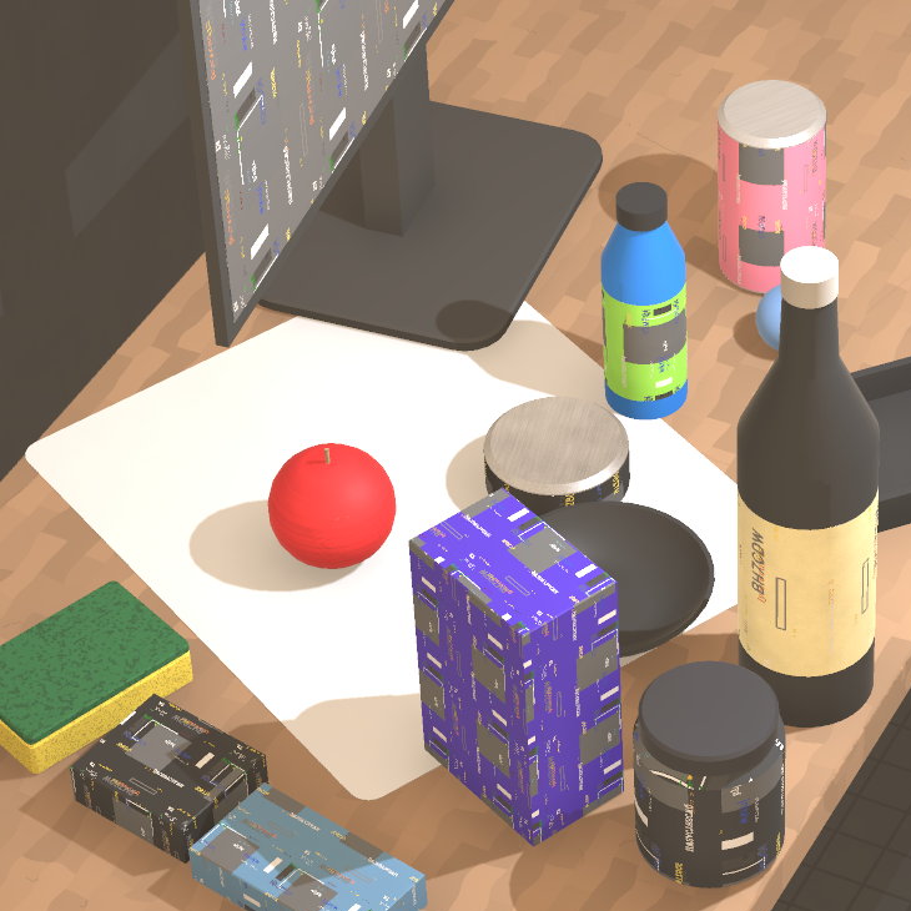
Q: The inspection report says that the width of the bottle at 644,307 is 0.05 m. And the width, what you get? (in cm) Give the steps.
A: Physical span ≈ 5.0 cm (given)
So the width is 5.0 cm.
